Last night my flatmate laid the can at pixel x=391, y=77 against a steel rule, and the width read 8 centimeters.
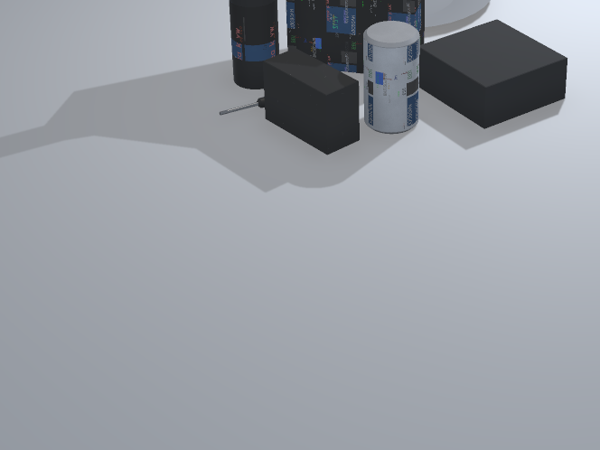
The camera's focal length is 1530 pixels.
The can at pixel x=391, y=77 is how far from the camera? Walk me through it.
True span = 8.0 cm (given)
Edges: (363, 77), (418, 77)
Span in the image = 418 - 363 = 55 px
Distance from the camera = focal length * true span / span in the image = 1530 * 8.0 / 55 = 222.5 cm
